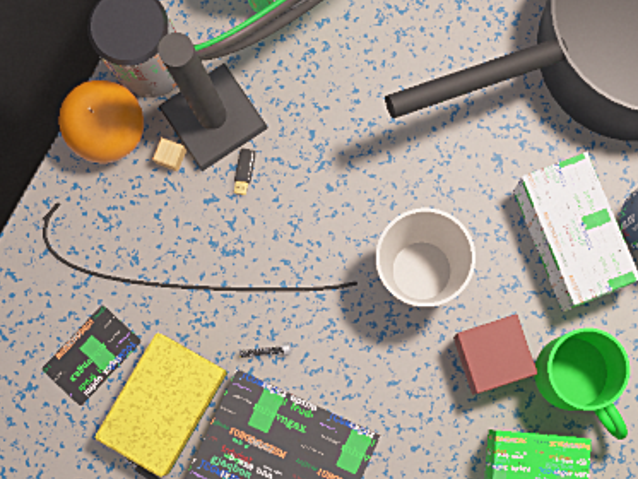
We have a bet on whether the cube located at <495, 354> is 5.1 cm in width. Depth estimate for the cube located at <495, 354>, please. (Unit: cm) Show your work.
Physical size ~ 6.1 cm
Edge pixels: (462, 365), (525, 344)
Size in the image = sqrt((525 - 462)**2 + (365 - 344)**2) = 66 px
Focal length ~ 1120 px
Distance = focal length * physical size / size in the image = 1120 * 6.1 / 66 = 103.5 cm
